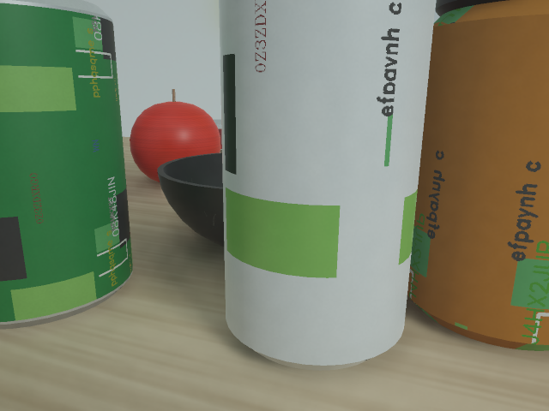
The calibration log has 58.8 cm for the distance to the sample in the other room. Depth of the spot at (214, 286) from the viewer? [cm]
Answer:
18.8
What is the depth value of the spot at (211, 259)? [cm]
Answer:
21.8
